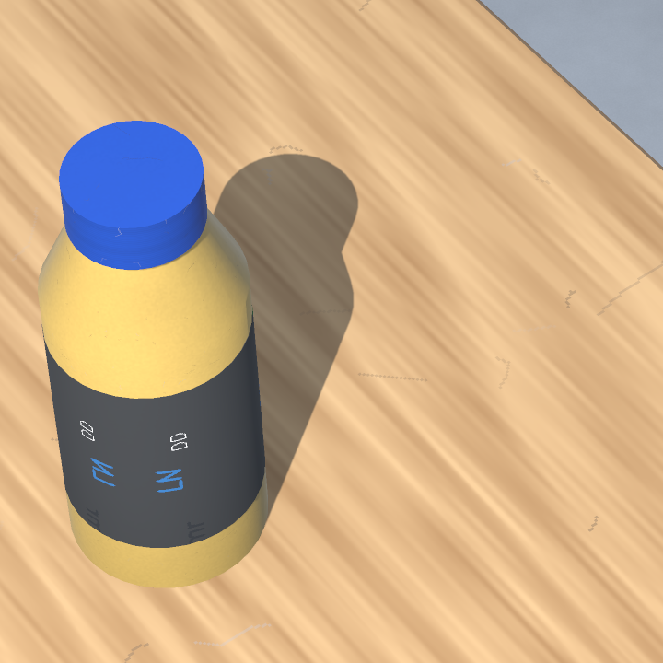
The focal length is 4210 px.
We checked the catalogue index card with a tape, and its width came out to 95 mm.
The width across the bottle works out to 44 mm.
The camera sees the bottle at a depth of 881 mm.
